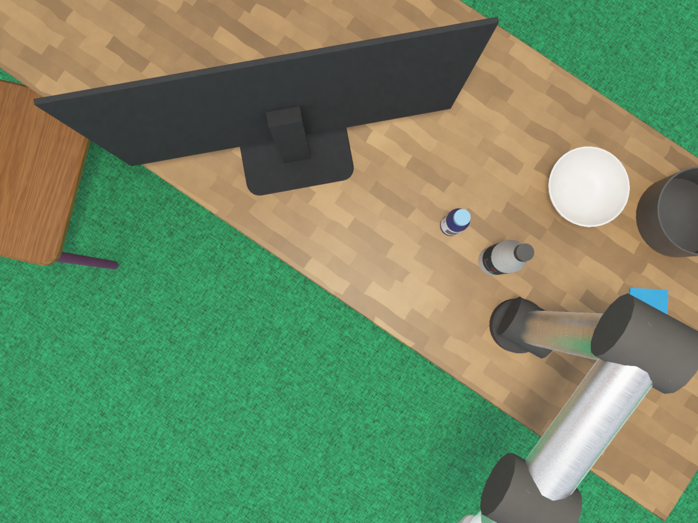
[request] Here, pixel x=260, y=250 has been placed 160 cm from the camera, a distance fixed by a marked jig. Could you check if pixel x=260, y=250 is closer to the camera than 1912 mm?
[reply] yes
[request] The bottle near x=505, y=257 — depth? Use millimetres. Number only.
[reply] 869
